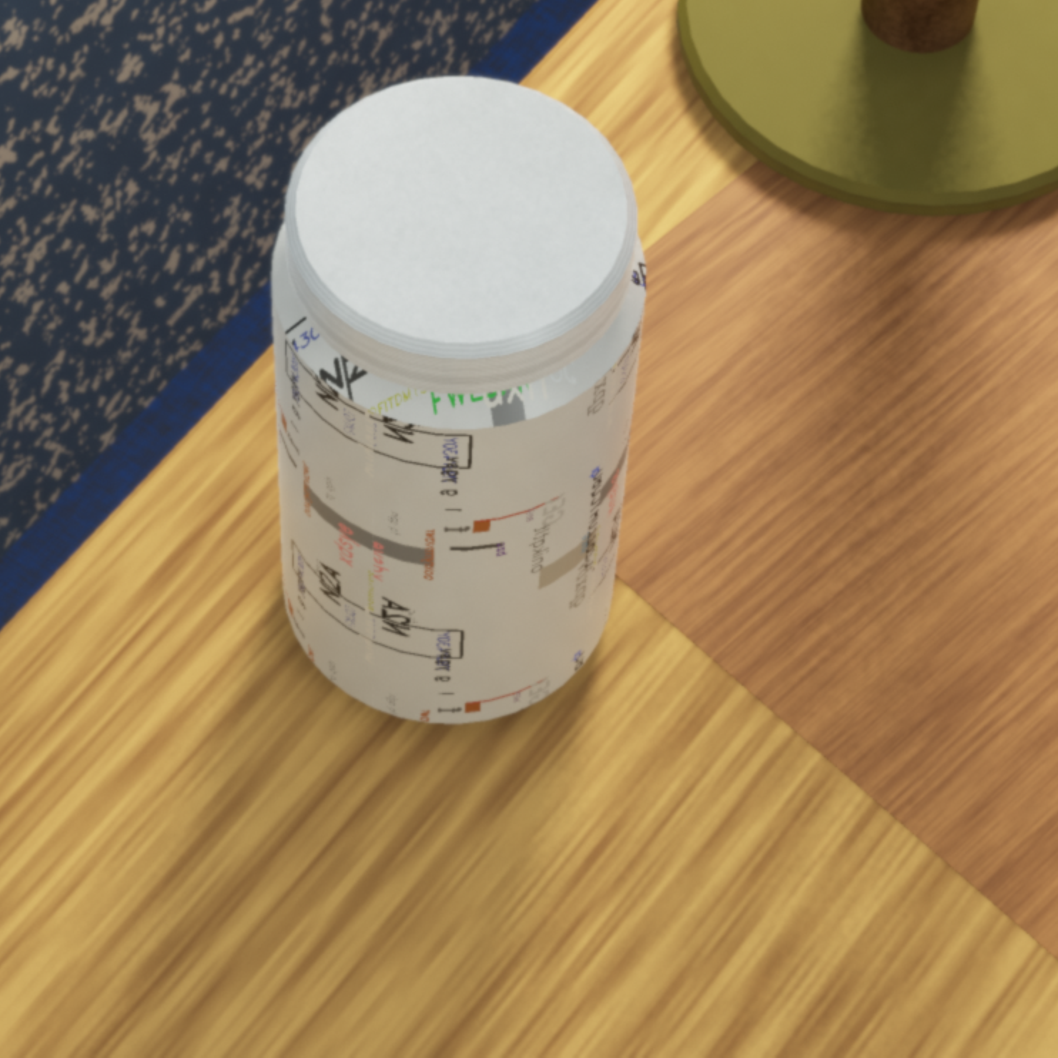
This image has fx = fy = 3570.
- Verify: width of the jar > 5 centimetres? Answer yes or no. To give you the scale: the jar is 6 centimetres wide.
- yes
